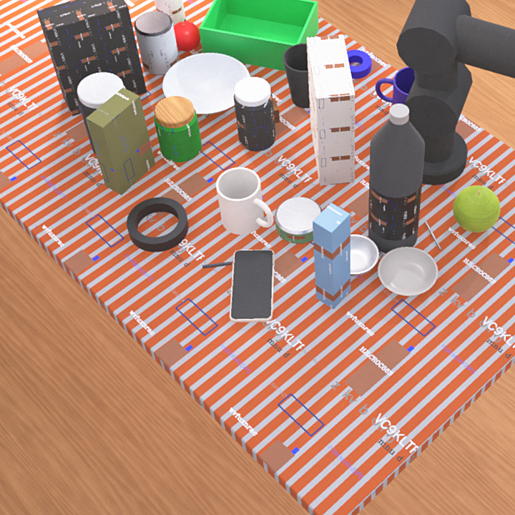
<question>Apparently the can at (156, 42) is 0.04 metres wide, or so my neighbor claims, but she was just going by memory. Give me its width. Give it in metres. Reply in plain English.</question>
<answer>It measures about 0.07 metres.</answer>
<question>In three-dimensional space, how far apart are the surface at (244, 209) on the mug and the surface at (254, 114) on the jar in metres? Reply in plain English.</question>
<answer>Somewhere around 0.2 metres.</answer>
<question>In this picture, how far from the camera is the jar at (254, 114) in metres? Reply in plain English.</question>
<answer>Looks like 1.82 metres.</answer>
